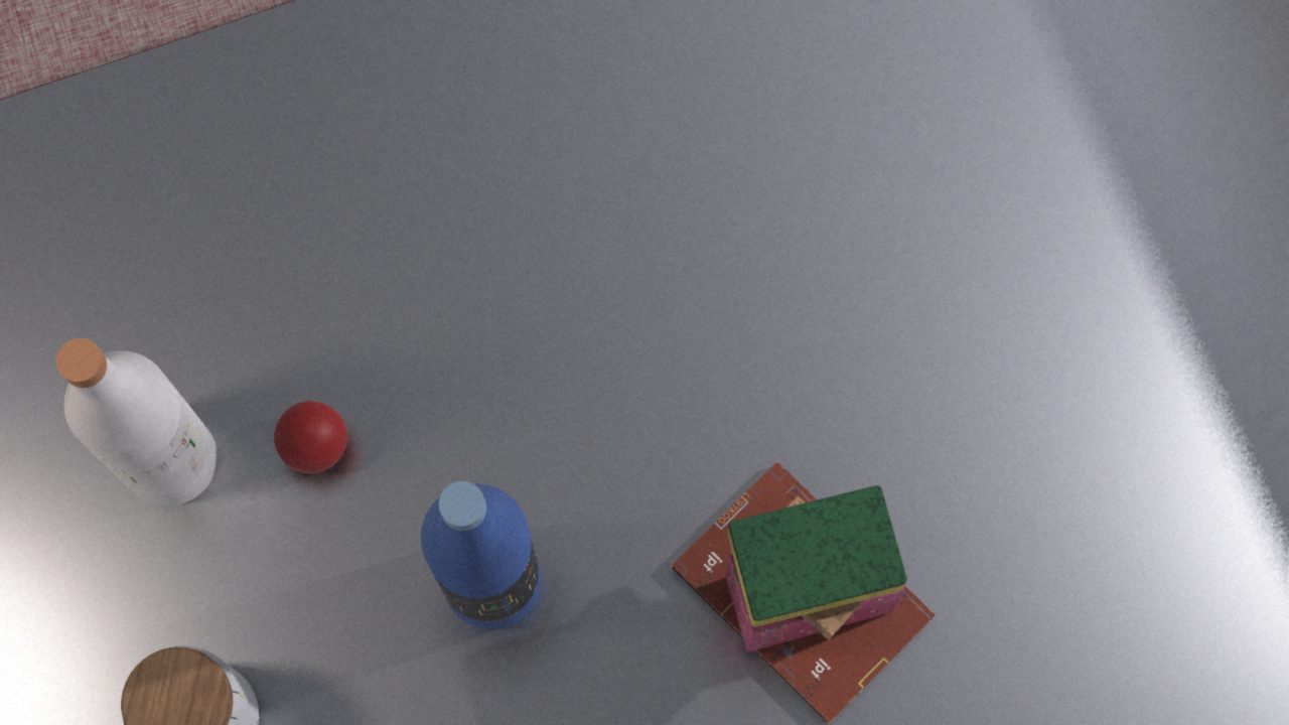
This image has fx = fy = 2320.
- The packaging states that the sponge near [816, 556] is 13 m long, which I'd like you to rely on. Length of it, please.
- Roughly 0.1 m. The 13 m figure must have the wrong number or unit.
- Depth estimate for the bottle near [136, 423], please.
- Roughly 1.6 m.
